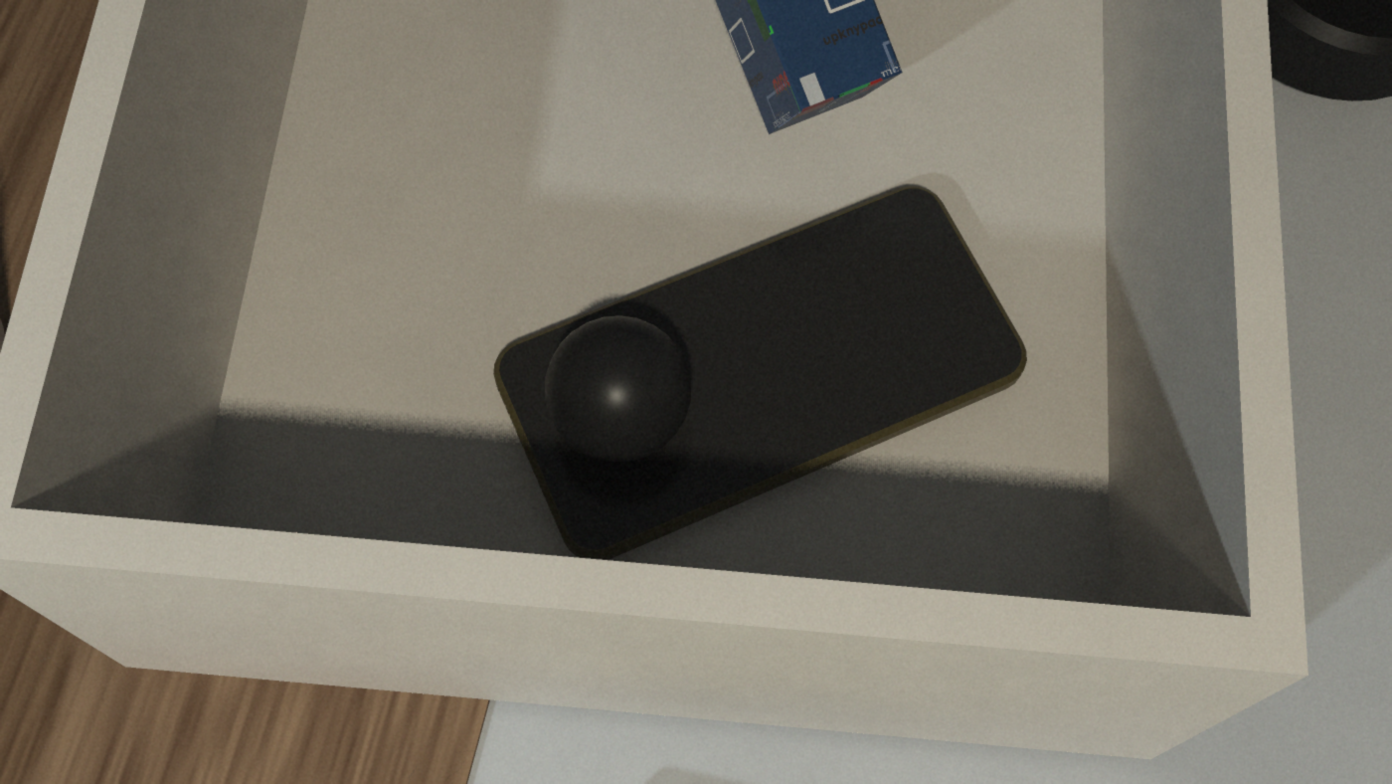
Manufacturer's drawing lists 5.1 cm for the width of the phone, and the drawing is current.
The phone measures 5.1 cm across.
